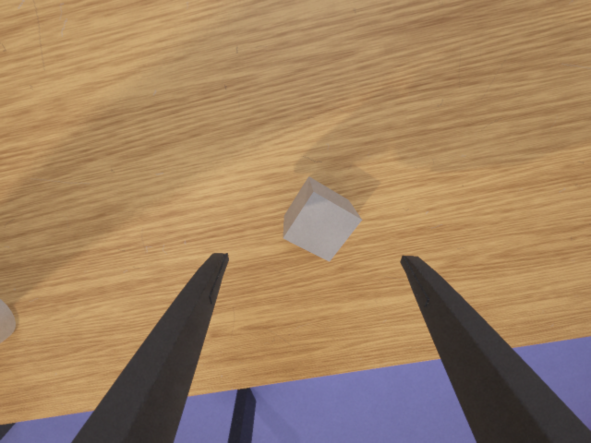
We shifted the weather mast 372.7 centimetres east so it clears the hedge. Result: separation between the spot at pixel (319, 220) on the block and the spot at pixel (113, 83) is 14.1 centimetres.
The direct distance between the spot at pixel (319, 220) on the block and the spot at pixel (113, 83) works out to 14.1 centimetres.
